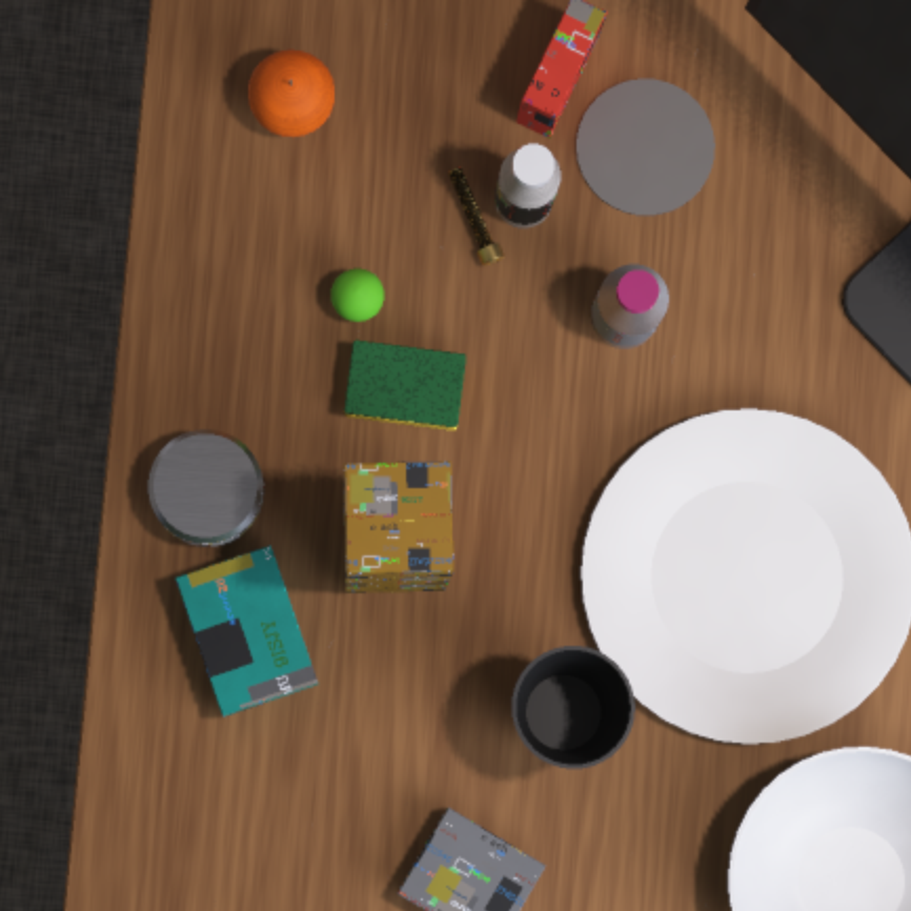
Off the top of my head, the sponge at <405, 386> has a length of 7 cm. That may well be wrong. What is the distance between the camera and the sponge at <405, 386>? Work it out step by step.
Physical size: about 8.3 cm
Opposite edges: (350, 378), (461, 392)
Size in pixels = sqrt((461 - 350)^2 + (392 - 378)^2) = 112 px
Focal length: about 3210 px
Distance from the camera = focal length * physical size / size in pixels = 3210 * 8.3 / 112 = 237.9 cm
